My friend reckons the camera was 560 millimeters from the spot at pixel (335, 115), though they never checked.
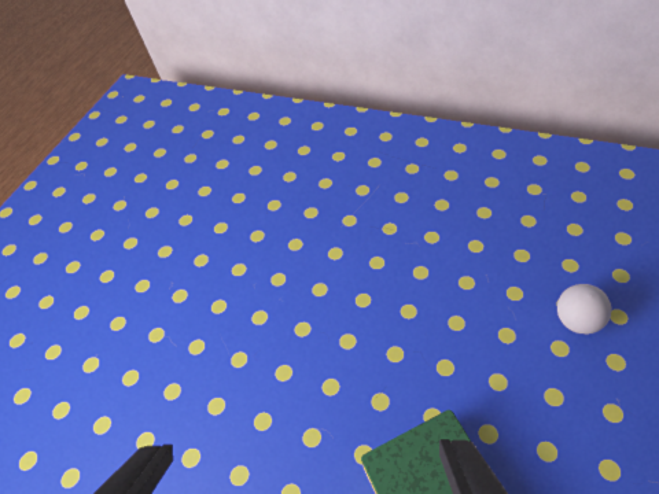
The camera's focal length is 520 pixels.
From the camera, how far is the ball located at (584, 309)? 392 millimeters
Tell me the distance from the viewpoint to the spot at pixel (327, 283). 482 millimeters
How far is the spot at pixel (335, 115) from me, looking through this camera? 621 millimeters
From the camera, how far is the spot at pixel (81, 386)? 455 millimeters
